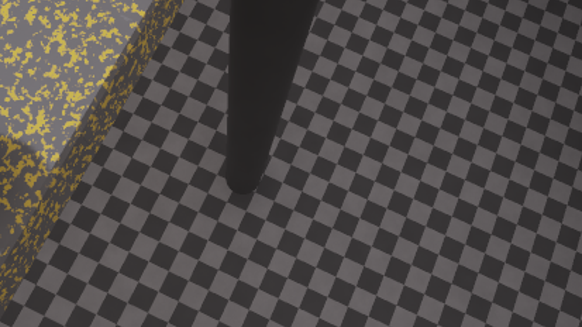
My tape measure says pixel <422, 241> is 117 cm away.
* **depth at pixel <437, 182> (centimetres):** 122
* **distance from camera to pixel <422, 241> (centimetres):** 117
